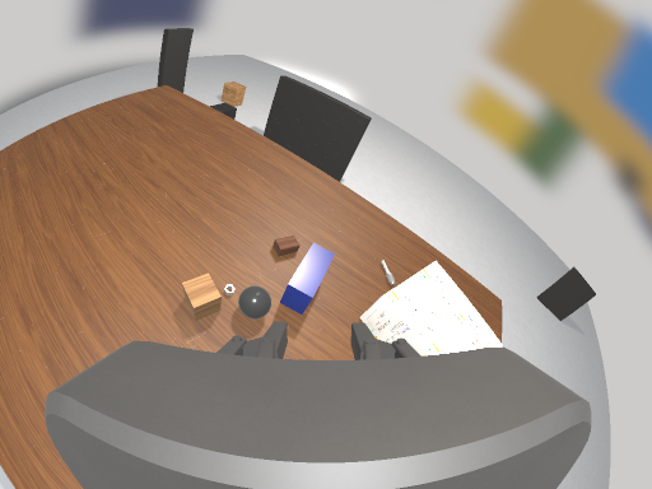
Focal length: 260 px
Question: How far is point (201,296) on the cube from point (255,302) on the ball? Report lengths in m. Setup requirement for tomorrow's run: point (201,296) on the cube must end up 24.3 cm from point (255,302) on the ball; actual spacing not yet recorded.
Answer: 0.065

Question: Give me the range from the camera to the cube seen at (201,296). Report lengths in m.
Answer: 0.281

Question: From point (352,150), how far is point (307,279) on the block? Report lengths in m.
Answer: 1.742

